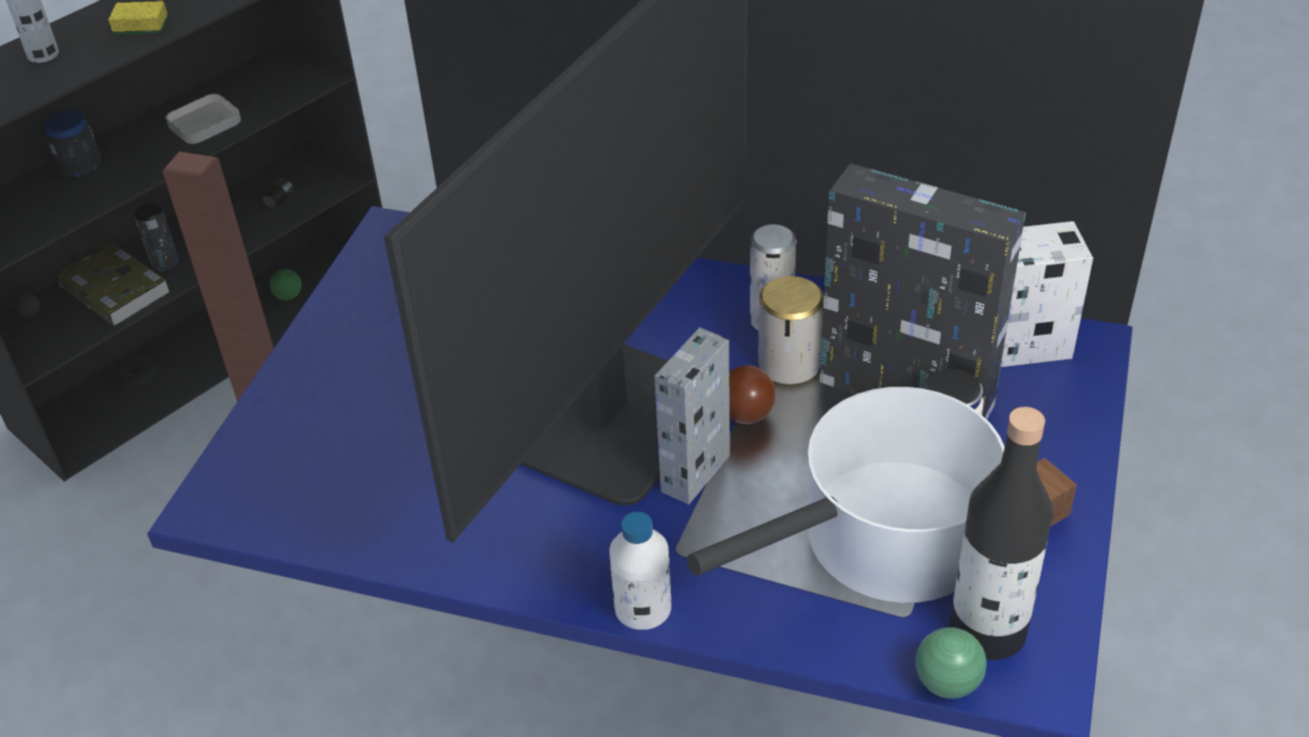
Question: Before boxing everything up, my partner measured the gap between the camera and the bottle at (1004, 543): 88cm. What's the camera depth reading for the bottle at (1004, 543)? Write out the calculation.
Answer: Depth ≈ 88.0 cm, as given
There's nothing to calculate: the depth is 88.0 cm.
